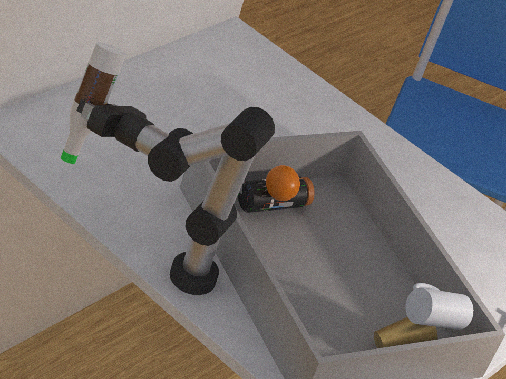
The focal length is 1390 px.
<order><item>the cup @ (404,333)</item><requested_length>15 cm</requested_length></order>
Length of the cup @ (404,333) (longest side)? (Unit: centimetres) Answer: 11
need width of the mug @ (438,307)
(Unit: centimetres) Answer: 7
